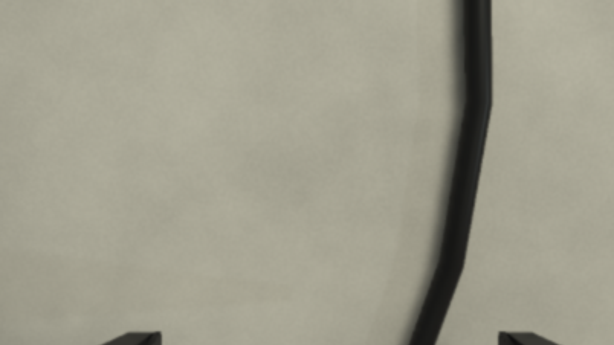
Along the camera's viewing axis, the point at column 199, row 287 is 168 millimeters out.
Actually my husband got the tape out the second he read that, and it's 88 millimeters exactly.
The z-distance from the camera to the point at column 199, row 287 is 88 millimeters.
